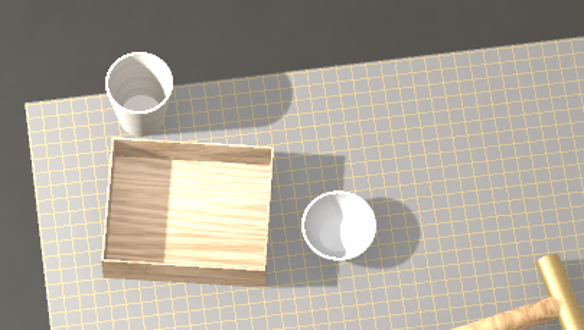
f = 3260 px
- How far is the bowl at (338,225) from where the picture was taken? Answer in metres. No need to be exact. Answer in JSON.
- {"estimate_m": 3.6}
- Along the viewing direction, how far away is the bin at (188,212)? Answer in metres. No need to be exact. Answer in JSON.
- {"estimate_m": 3.6}
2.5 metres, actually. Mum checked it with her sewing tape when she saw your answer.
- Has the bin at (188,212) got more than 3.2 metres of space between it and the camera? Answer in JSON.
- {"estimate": false}
